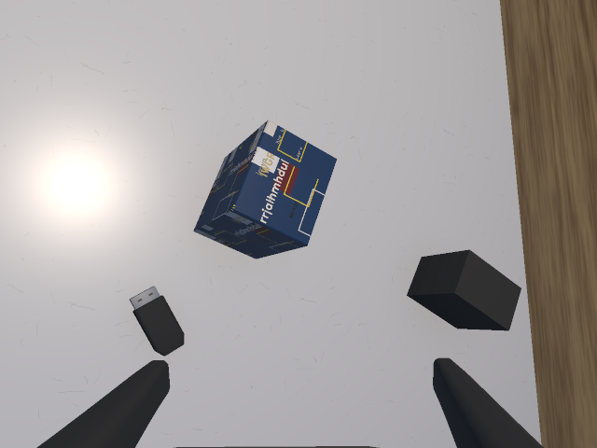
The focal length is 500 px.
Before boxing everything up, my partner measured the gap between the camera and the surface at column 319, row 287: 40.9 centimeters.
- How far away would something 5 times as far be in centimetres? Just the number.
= 204.5
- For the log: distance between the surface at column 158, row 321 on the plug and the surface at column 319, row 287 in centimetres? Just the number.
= 13.1
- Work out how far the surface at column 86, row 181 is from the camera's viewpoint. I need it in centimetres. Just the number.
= 34.5
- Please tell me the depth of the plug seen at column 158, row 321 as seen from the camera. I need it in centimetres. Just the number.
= 34.1
